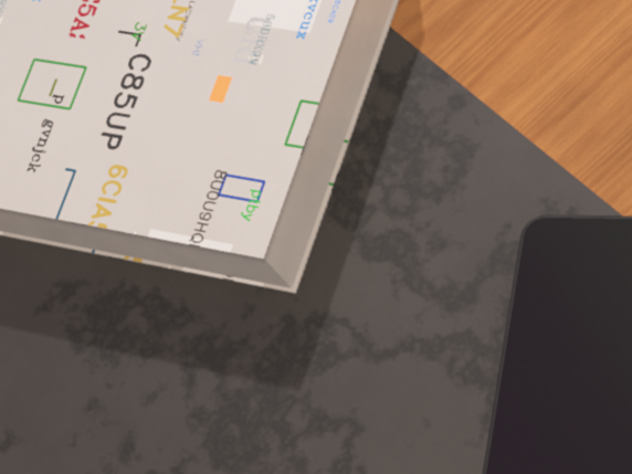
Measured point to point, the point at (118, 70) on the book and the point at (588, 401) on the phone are 247 mm apart.
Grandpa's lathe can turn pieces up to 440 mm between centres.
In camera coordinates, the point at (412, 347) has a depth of 963 mm.
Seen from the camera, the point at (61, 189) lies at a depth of 1010 mm.
